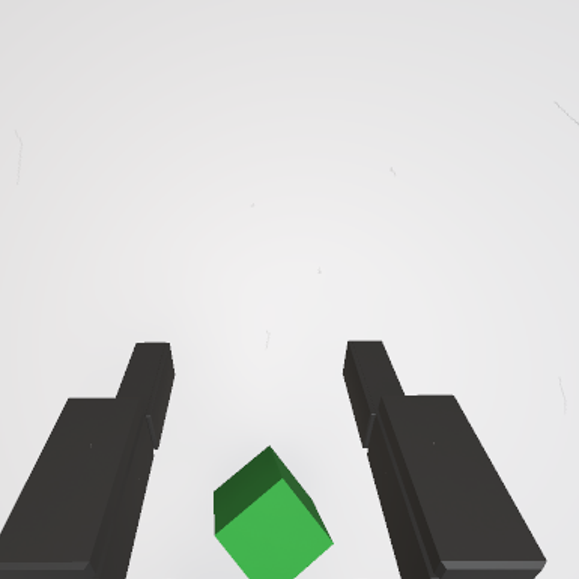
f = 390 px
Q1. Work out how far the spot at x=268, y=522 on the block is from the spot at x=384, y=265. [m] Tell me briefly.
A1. roughly 0.11 m

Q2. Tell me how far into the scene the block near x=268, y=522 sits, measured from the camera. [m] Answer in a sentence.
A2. It's about 0.133 m away.

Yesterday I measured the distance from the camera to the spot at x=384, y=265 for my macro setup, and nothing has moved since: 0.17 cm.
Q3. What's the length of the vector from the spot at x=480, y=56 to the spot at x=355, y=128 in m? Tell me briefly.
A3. ~0.069 m

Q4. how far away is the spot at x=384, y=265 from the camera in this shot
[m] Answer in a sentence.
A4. That 0.17 cm doesn't fit this picture. I'd estimate 0.174 m.

